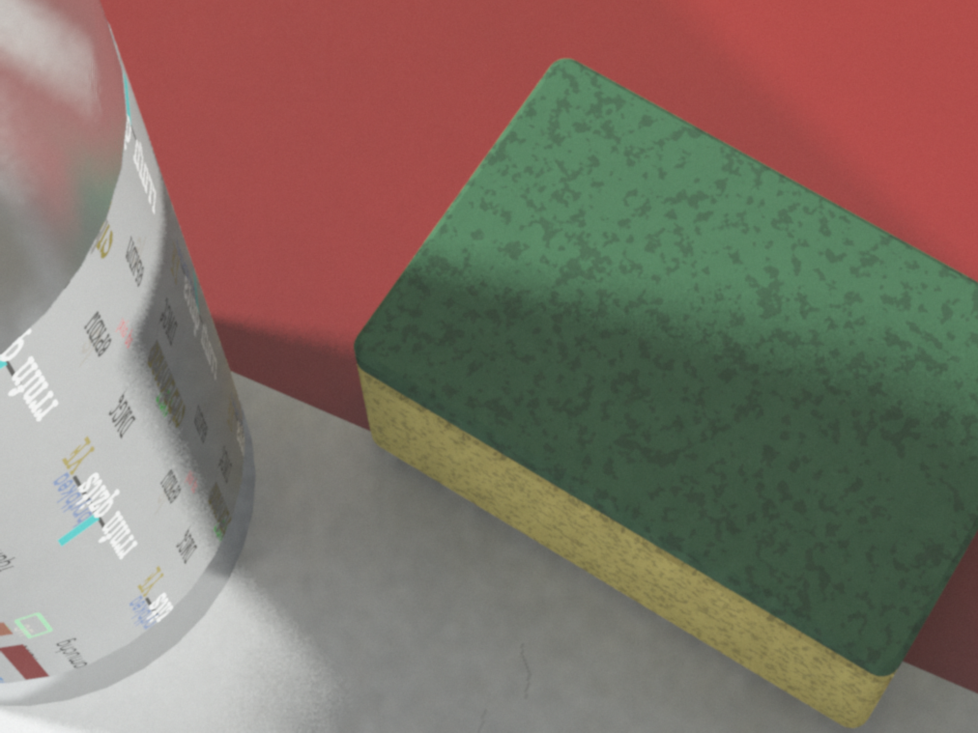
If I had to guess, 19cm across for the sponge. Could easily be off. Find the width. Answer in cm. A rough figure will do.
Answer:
9cm
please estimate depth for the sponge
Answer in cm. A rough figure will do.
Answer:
32cm
